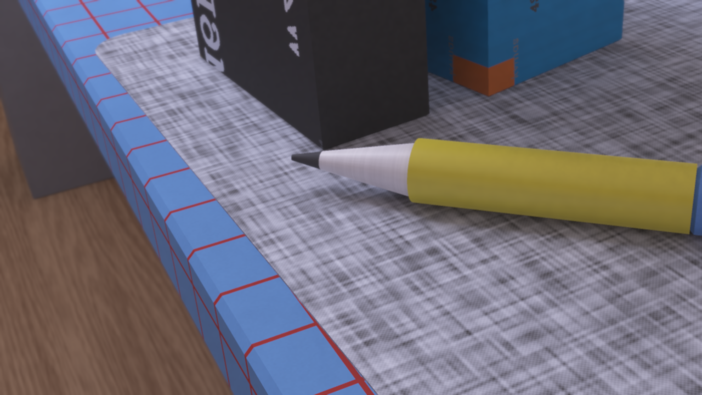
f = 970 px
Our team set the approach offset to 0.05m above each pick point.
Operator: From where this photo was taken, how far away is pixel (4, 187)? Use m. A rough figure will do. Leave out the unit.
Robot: 1.94
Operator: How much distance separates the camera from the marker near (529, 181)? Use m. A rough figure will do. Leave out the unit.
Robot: 0.23
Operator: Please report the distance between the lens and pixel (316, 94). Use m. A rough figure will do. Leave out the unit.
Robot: 0.27
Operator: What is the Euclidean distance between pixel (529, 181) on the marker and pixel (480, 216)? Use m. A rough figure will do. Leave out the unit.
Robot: 0.02
